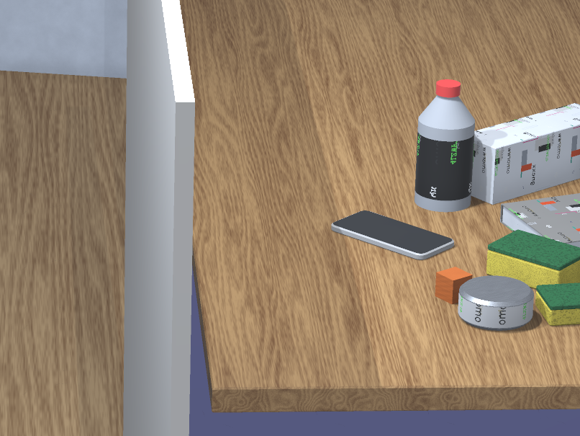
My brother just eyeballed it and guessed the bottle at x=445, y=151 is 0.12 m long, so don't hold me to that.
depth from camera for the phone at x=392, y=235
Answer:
3.81 m
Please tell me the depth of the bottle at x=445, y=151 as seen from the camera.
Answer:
3.88 m
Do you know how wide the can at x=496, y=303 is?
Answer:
0.08 m
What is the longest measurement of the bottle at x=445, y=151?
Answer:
0.16 m
